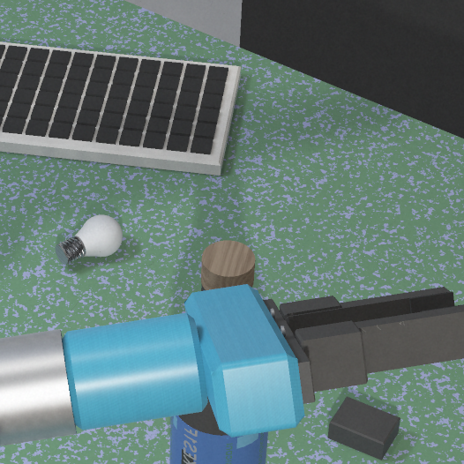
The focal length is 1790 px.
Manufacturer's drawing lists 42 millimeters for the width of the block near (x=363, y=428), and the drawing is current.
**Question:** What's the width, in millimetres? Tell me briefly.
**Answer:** The width of the block near (x=363, y=428) is 42 millimeters.

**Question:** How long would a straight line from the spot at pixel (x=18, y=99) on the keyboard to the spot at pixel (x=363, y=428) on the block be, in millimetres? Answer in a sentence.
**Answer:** The segment joining the spot at pixel (x=18, y=99) on the keyboard and the spot at pixel (x=363, y=428) on the block has a length of 434 millimeters.

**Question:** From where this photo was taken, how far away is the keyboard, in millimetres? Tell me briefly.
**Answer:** The keyboard sits 1457 millimeters from the camera.

